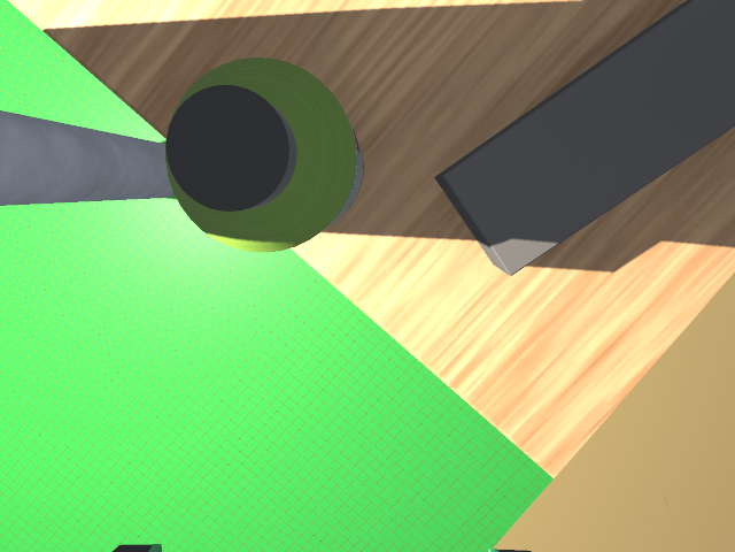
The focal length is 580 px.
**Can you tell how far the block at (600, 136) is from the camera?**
~22.5 centimetres.

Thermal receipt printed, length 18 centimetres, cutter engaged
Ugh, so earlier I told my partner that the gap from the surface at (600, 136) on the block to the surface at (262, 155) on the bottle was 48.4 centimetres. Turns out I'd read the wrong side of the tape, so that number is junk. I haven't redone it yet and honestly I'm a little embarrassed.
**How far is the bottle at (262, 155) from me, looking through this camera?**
~14.1 centimetres.

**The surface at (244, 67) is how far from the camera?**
~17 centimetres.

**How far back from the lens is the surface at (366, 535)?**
~106.5 centimetres.

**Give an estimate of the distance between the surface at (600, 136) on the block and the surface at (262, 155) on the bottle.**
~14.4 centimetres.

